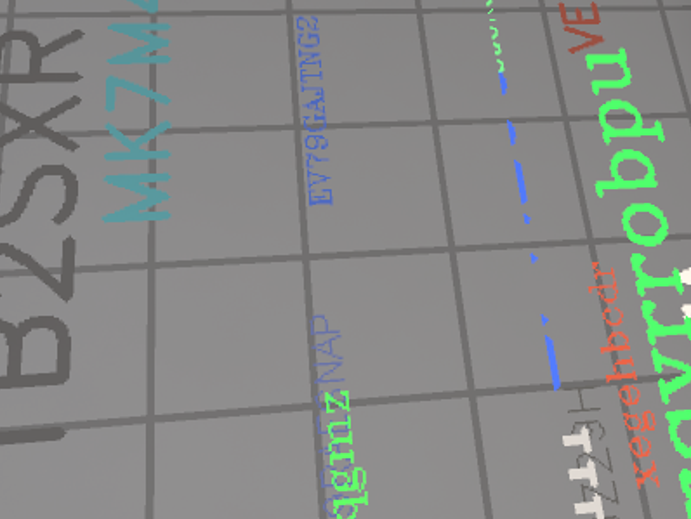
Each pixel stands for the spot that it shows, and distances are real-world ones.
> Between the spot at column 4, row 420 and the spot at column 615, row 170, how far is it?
0.195m.
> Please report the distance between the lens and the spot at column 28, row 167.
0.225m.
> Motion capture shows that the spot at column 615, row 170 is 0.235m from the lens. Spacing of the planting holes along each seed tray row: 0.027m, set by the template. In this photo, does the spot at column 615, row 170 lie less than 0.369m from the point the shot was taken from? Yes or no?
Yes.
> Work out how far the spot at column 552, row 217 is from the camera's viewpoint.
0.228m.
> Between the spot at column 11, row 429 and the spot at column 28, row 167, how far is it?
0.077m.
